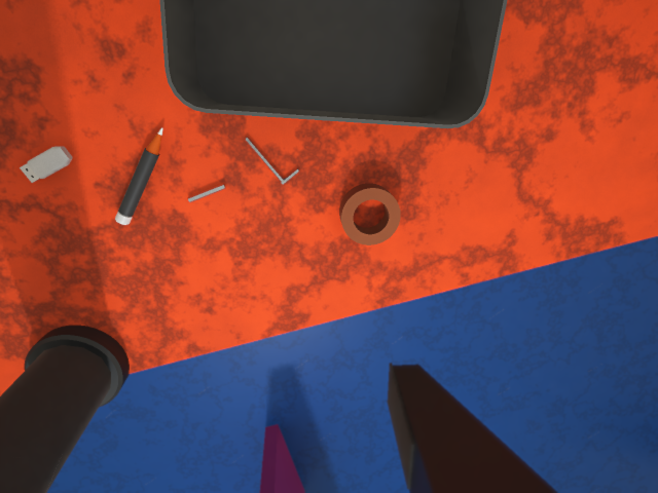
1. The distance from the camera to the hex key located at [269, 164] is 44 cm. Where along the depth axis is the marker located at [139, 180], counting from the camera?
About 42.4 cm
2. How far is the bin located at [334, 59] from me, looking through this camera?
About 40.7 cm
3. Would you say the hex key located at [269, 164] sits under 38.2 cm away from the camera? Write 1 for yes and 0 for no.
0
